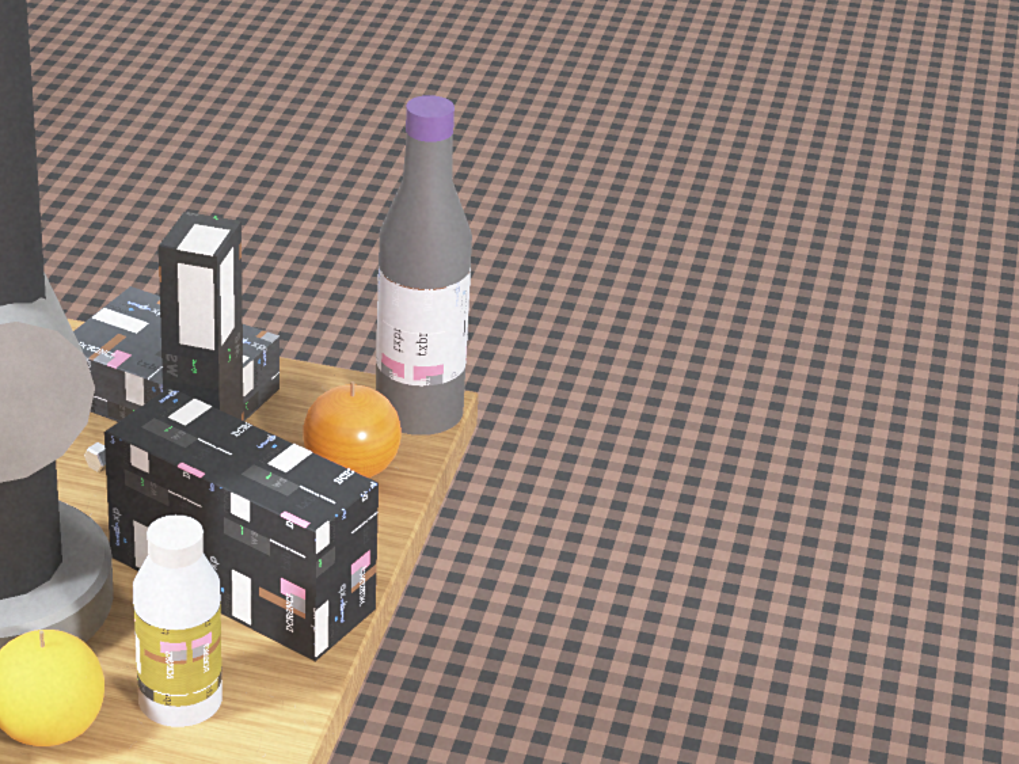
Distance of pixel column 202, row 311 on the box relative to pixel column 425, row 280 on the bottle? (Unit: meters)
0.16 m.
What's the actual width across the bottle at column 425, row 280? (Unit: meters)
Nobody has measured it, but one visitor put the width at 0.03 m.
0.06 m.
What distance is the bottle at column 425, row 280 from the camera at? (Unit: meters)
1.48 m.
